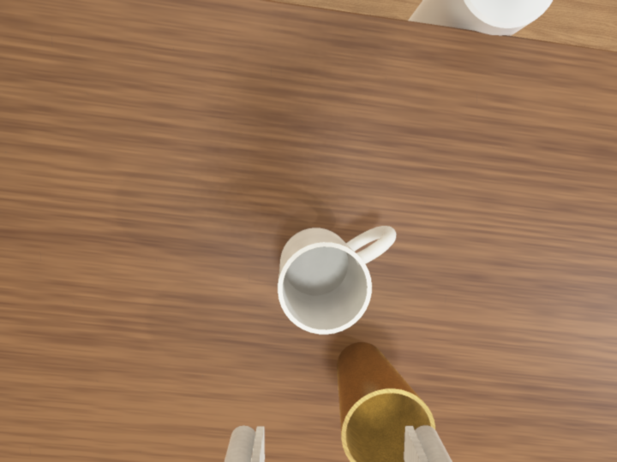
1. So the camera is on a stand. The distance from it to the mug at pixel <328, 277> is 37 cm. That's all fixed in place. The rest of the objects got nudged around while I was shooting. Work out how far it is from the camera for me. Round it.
The camera is 37 cm from the mug at pixel <328, 277>.
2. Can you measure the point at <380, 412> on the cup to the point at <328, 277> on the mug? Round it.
I get 12 cm.
